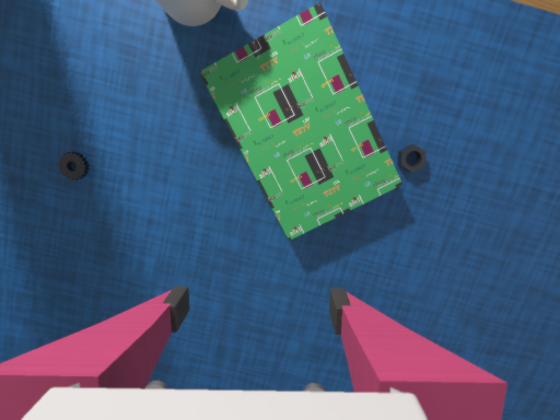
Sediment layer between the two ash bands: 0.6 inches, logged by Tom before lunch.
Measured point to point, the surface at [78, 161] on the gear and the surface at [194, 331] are 9.6 inches apart.
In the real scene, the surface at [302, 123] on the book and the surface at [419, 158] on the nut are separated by 5.4 inches, point to point.
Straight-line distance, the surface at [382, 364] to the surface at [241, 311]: 13.7 inches.
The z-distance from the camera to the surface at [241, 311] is 16.3 inches.
